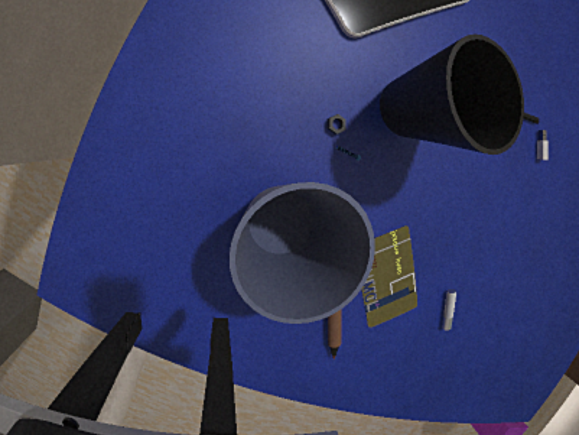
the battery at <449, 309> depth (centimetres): 28.4
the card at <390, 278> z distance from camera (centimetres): 27
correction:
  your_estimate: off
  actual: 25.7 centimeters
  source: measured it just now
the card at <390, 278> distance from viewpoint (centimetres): 25.7
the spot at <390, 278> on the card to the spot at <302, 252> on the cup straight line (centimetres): 8.8
